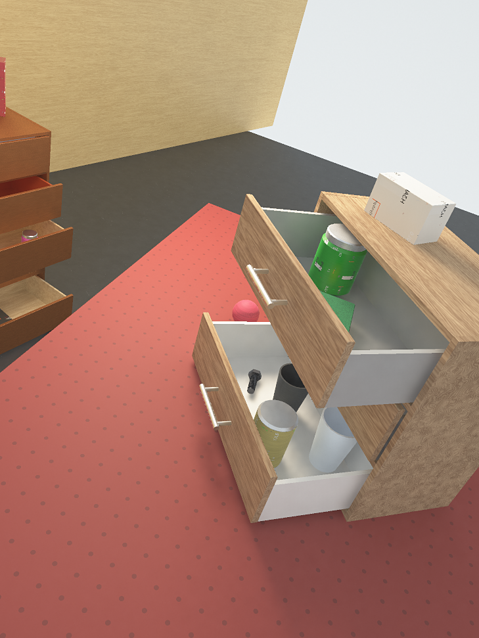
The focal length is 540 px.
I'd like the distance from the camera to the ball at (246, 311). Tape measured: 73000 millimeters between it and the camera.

Roughly 1292 millimeters. The 73000 millimeters figure must have the wrong number or unit.

